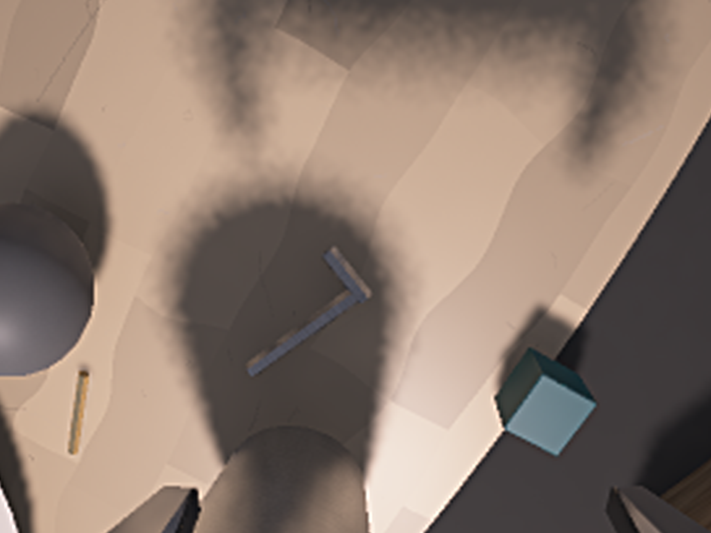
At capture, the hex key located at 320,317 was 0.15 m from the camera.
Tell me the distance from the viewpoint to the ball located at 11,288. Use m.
0.12 m
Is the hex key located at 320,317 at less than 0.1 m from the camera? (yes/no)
no
